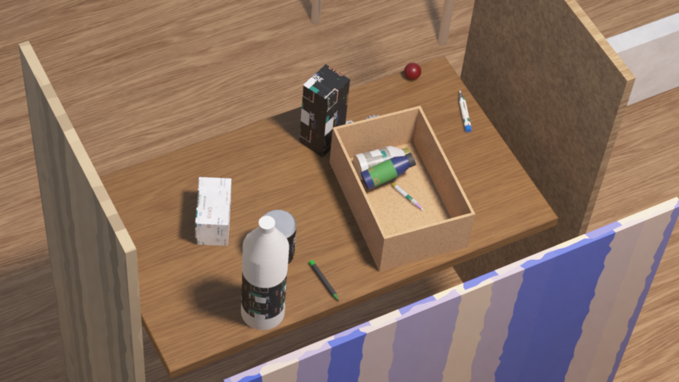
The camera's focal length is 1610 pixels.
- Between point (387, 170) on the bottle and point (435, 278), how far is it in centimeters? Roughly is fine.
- I'd say 91 centimeters.
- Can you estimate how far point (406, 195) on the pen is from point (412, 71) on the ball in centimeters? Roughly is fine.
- Around 33 centimeters.
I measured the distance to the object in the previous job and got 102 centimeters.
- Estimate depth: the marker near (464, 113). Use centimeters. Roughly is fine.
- It's 359 centimeters away.
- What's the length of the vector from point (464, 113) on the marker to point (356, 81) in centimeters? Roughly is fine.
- Straight line: 109 centimeters.
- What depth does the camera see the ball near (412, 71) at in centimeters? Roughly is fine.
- Estimated at 363 centimeters.
